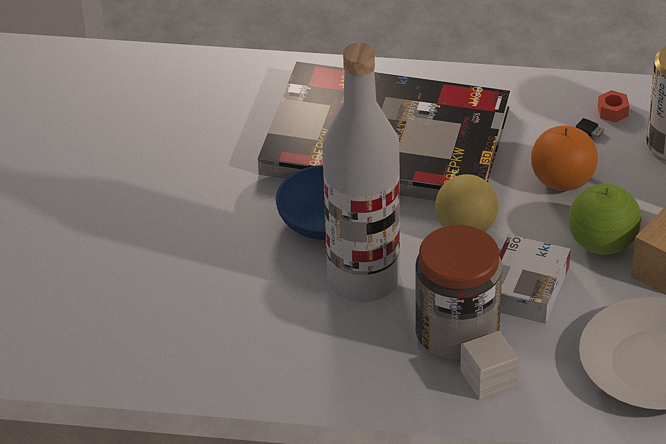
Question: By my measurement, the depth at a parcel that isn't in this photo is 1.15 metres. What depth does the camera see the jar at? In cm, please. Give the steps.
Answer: Real size ≈ 13.5 cm
Opposite edges: (457, 359), (459, 225)
Size in pixels = √((459 - 457)² + (359 - 225)²) = 134 px
Focal length ≈ 2120 px
Depth = focal length · real size / size in pixels = 2120 · 13.5 / 134 = 213.6 cm
